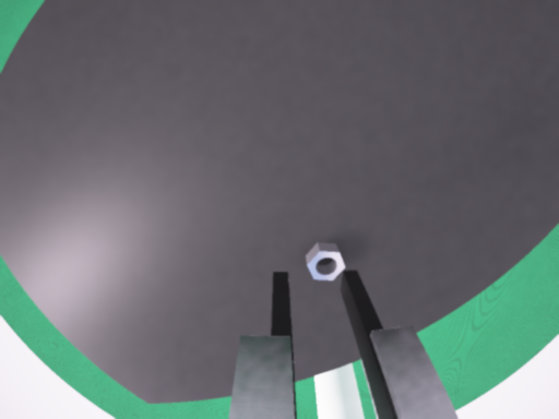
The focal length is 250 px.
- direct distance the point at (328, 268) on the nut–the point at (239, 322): 0.104 metres
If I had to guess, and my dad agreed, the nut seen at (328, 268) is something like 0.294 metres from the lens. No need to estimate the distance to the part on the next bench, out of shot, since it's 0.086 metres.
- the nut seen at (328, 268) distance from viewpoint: 0.19 metres
